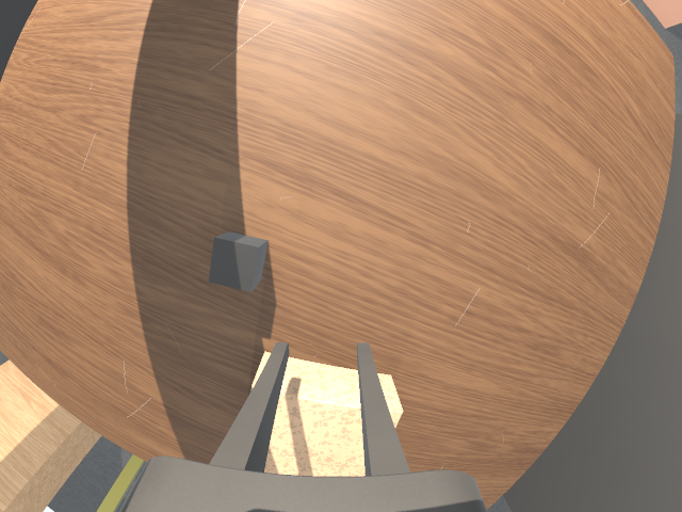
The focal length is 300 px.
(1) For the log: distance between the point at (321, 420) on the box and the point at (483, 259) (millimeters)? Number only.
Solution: 151
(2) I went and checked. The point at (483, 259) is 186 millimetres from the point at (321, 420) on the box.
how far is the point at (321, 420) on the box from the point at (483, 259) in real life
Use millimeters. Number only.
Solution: 186
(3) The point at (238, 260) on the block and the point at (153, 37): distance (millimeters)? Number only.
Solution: 228
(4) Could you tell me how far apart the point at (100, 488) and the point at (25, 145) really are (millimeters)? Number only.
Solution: 3183
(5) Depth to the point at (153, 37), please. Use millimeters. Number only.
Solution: 187
